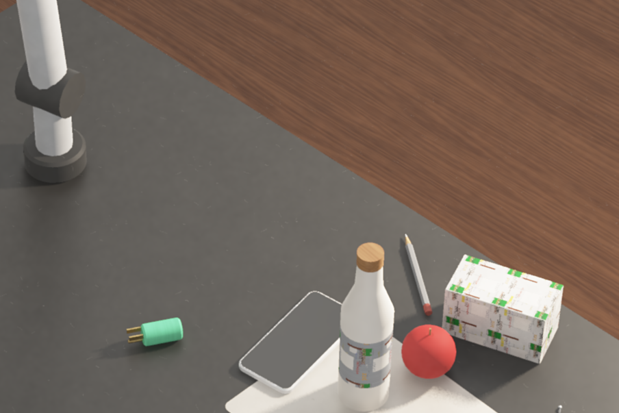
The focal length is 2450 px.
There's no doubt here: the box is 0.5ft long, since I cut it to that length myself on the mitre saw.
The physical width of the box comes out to 0.3ft.
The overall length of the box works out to 0.5ft.
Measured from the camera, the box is 10.2ft away.
